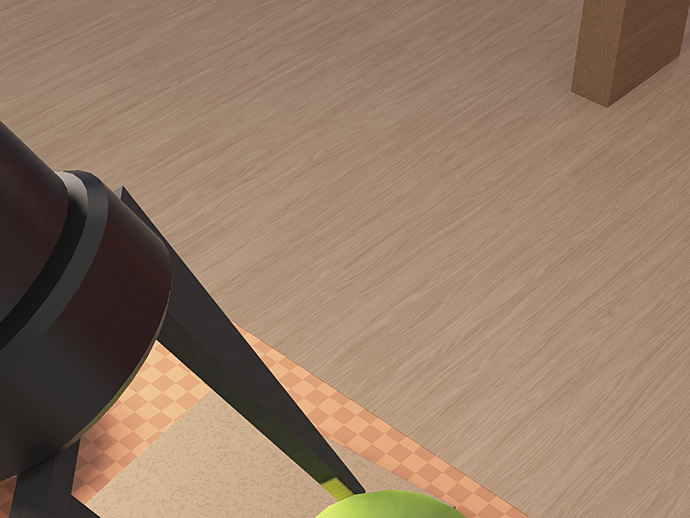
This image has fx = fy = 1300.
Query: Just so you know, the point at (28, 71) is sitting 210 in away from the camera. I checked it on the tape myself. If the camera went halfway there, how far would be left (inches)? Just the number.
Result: 105
